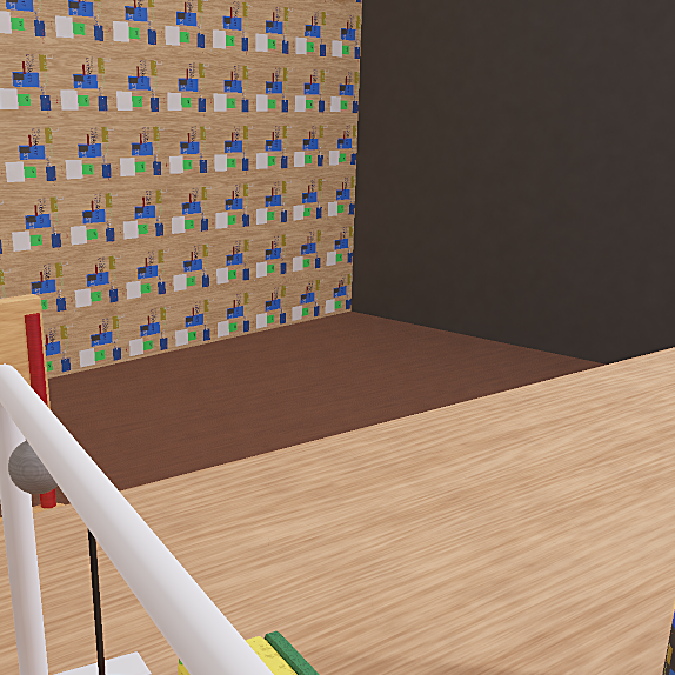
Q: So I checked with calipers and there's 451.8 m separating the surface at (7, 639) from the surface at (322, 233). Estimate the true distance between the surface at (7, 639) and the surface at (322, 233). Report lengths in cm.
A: It looks closer to 451.8 centimetres, so I'd double-check that 451.8 m.
